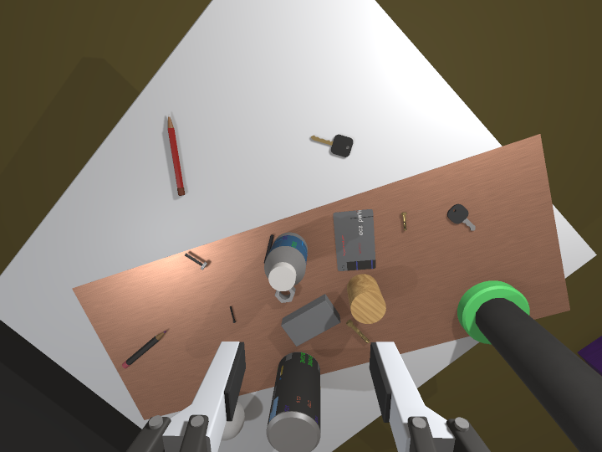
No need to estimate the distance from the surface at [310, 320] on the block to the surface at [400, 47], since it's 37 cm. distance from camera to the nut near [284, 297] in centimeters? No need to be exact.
47
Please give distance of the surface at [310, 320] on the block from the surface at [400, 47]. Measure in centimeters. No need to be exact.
37
